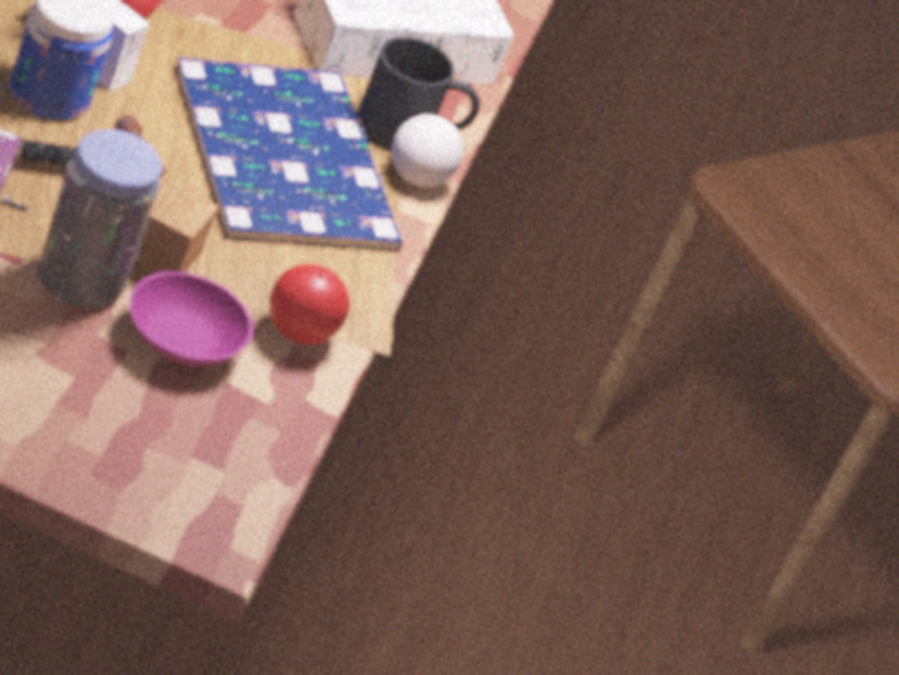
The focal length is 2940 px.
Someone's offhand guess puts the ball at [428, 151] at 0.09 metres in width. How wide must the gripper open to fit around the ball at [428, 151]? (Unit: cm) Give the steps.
Depth ≈ 273.9 cm
Edge pixels: (393, 151), (461, 151)
Span in the image = 461 − 393 = 68 px
Real span = depth × span in the image / focal length = 273.9 × 68 / 2940 = 6.3 cm
